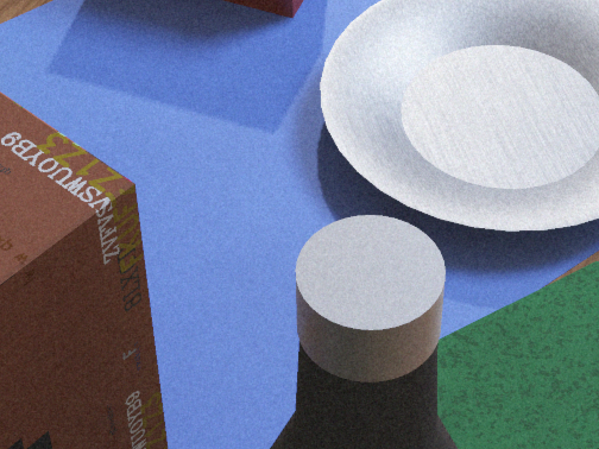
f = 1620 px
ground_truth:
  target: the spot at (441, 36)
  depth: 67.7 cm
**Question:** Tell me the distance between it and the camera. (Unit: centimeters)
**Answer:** 67.7 cm

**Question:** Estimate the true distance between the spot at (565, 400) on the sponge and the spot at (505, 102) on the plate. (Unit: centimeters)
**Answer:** Around 17.2 cm

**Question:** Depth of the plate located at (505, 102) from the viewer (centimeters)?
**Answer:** Around 65.5 cm

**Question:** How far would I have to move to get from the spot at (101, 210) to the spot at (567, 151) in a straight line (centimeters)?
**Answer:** Around 32.6 cm

